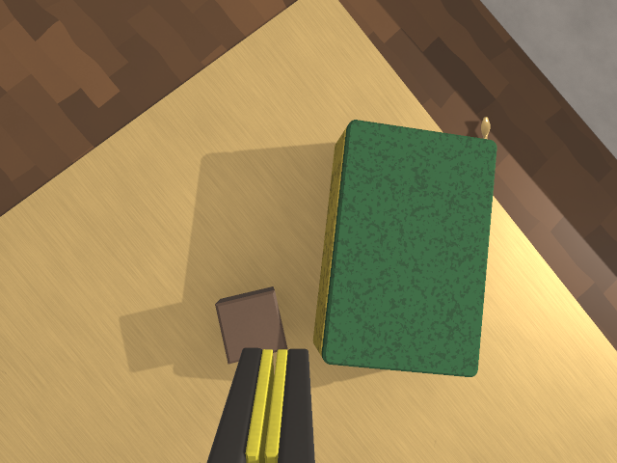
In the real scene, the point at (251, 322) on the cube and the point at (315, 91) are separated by 12 cm, point to point.
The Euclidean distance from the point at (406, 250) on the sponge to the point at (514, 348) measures 9 cm.
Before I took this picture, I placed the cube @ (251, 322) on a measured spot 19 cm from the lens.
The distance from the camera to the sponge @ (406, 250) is 19 cm.
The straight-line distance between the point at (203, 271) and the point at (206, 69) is 10 cm.
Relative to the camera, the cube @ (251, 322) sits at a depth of 19 cm.
